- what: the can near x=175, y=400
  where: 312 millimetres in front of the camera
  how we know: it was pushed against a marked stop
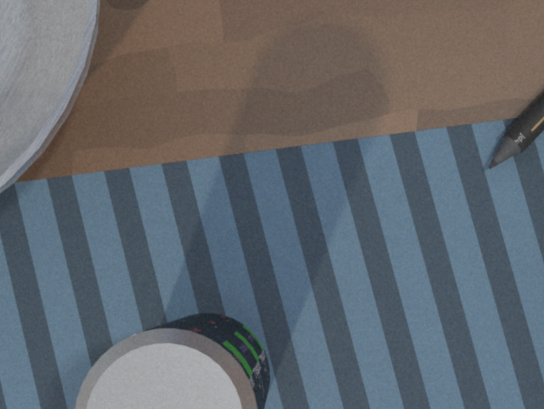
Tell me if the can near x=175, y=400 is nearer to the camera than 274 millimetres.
No.
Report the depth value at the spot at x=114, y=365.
313 millimetres.
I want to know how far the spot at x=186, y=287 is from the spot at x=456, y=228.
138 millimetres.
